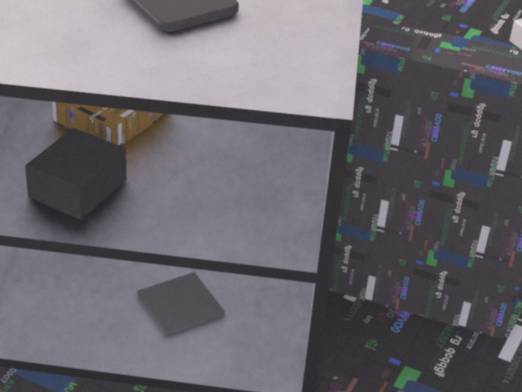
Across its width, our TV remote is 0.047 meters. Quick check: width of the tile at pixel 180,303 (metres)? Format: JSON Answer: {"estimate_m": 0.064}
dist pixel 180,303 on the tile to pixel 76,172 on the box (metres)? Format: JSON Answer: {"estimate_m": 0.201}
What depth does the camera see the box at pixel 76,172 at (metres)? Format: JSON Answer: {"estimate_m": 0.947}
